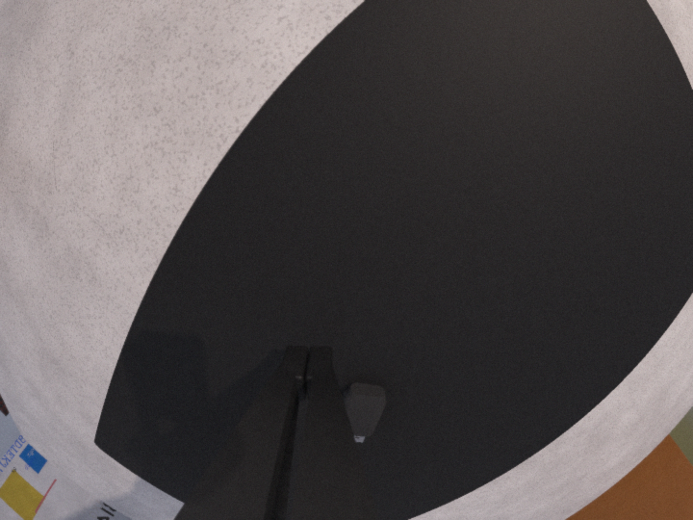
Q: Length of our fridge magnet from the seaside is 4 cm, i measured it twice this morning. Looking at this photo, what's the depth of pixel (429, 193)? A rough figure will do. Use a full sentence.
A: Along the camera's viewing axis, pixel (429, 193) is 10 cm out.
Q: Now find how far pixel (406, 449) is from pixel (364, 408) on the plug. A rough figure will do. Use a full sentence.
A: Taking depth into account, pixel (364, 408) on the plug and pixel (406, 449) are 6 cm apart.
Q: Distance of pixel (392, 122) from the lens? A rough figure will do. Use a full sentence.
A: In camera coordinates, pixel (392, 122) has a depth of 9 cm.
